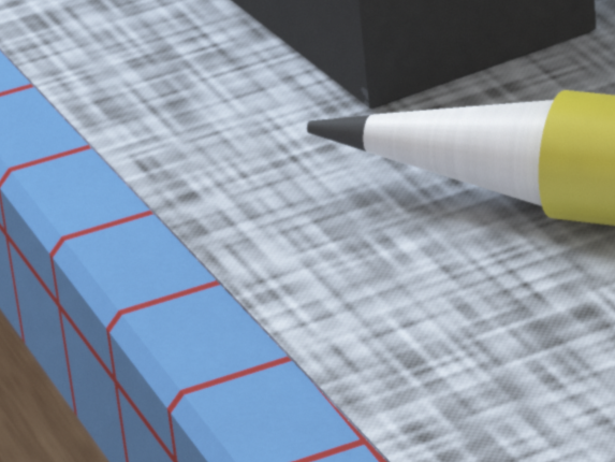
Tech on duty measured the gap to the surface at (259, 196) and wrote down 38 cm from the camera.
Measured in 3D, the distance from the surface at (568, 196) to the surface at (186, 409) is 4.6 cm.
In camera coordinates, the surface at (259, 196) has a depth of 38 cm.
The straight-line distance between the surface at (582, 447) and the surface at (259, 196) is 6.1 cm.
